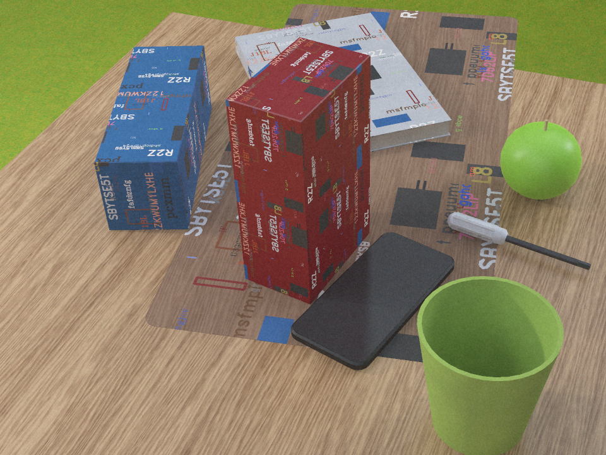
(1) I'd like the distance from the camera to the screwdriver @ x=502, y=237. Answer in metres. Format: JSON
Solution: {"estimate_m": 0.784}
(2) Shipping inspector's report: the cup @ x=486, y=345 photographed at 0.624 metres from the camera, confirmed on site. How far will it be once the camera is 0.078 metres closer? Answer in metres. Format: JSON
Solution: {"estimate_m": 0.546}
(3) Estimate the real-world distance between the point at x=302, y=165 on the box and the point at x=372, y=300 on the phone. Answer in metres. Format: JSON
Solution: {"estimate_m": 0.131}
